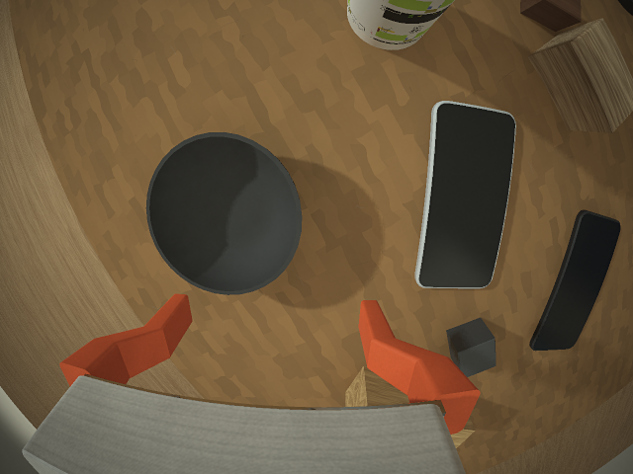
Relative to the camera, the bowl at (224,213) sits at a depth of 22.7 centimeters.
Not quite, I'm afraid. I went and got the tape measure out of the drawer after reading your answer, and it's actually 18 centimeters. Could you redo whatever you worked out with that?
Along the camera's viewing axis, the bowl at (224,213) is 18 centimeters out.
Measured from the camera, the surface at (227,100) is 16.2 centimeters away.
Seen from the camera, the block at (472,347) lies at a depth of 17.3 centimeters.
